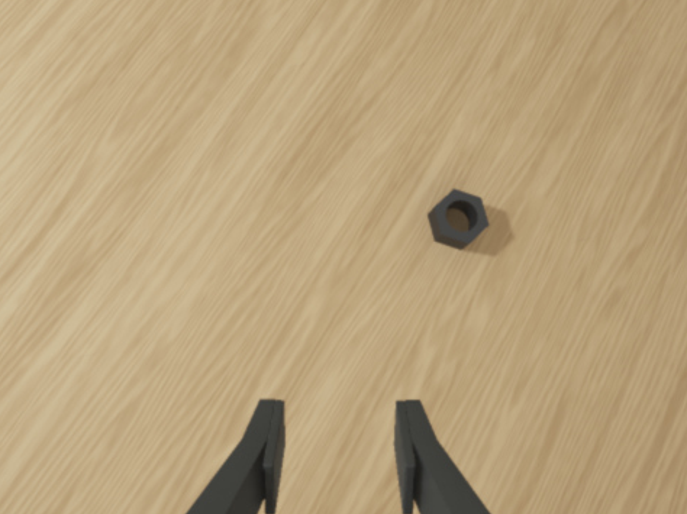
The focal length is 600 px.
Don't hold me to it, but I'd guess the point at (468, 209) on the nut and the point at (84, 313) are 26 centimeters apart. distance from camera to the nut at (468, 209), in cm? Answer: 38.6 cm
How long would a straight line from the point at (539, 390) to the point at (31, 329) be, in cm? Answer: 30.5 cm
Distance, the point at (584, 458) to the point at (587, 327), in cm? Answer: 8.1 cm
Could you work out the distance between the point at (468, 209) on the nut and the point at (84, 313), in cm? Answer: 24.2 cm
